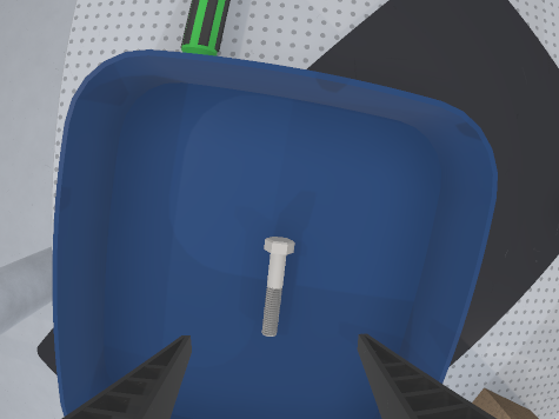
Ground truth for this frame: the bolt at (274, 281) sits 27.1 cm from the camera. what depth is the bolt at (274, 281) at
27.1 cm
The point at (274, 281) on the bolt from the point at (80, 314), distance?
15 cm
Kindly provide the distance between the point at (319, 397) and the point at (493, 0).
38.7 cm
